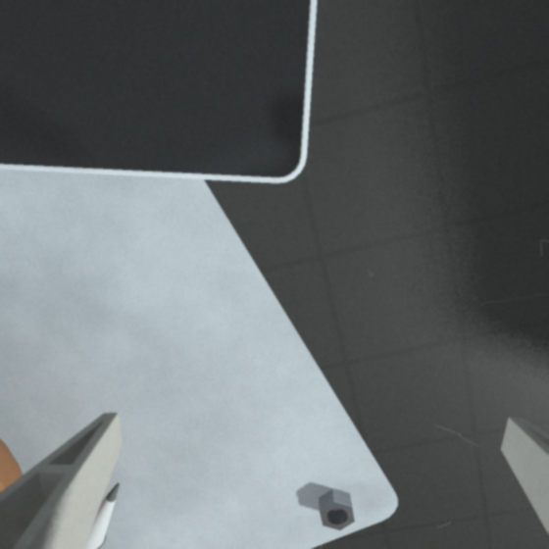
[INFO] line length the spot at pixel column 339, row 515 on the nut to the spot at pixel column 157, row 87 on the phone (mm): 211
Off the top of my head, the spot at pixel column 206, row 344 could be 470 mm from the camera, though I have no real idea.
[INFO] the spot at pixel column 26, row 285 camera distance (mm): 188
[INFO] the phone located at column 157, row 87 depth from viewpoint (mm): 153
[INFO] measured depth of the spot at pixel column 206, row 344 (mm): 194
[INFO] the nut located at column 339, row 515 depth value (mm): 219
